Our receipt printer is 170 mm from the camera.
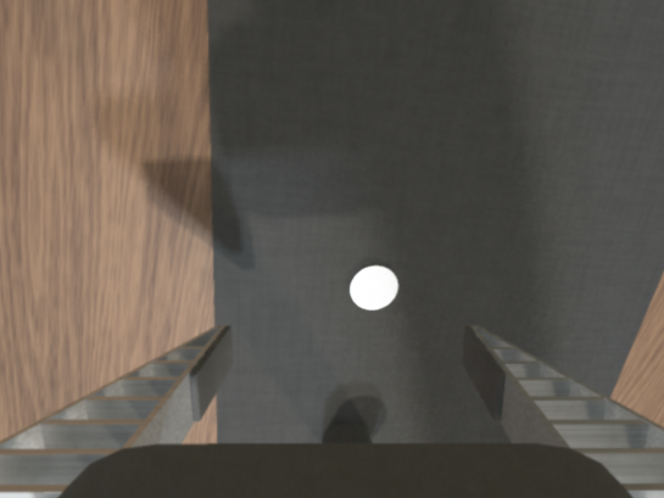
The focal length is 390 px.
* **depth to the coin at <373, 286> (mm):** 191
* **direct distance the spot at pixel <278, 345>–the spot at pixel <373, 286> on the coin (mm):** 57
